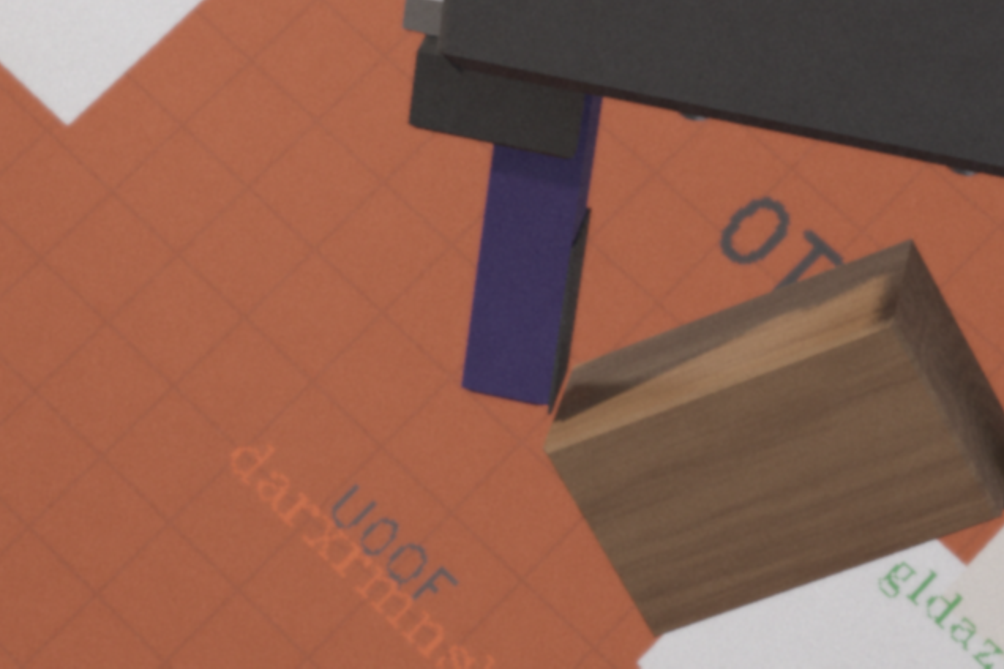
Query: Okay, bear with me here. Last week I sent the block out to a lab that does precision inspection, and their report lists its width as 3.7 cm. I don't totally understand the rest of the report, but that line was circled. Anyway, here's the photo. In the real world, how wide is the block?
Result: 3.7 cm
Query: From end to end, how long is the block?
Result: 5.5 cm
